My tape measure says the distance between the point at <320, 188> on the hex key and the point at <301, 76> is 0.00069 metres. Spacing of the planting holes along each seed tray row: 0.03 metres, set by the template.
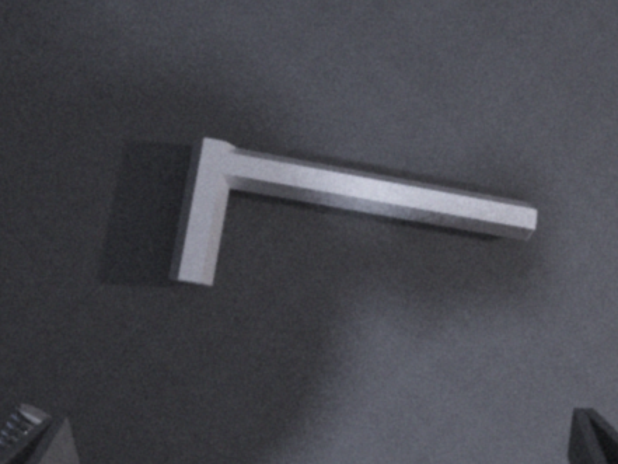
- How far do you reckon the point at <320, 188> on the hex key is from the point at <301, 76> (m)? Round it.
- About 0.03 metres, going by the photo. Is 0.00069 metres a typo?
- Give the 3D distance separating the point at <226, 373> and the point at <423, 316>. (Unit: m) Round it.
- 0.05 metres
